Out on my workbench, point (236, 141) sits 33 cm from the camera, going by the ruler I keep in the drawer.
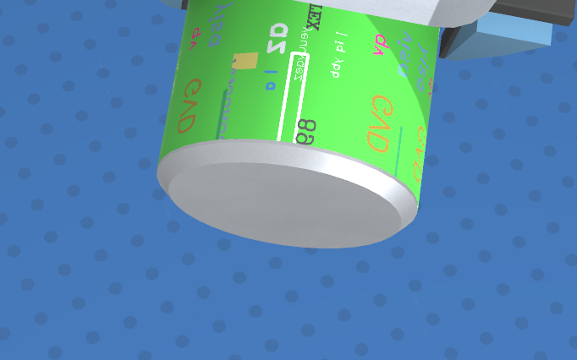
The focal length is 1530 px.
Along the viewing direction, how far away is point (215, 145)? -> 33.3 cm
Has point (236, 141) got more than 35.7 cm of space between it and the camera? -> no
